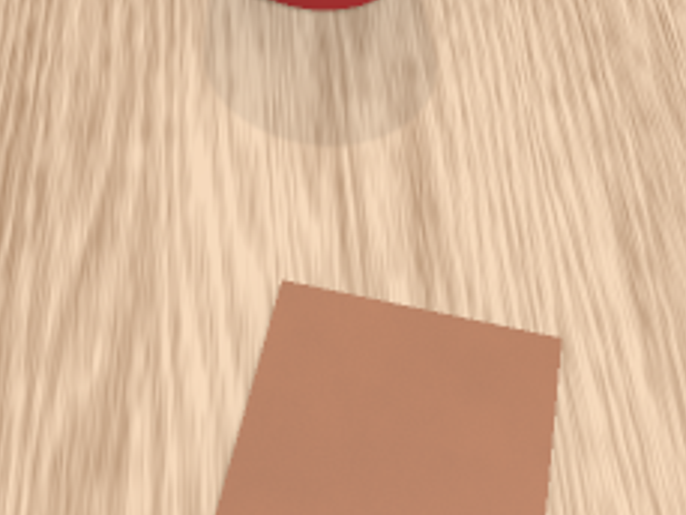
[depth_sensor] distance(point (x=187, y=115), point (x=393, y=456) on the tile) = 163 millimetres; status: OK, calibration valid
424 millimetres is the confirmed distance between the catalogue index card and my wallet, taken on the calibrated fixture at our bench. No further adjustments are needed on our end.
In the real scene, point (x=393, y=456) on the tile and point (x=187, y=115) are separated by 163 millimetres, point to point.
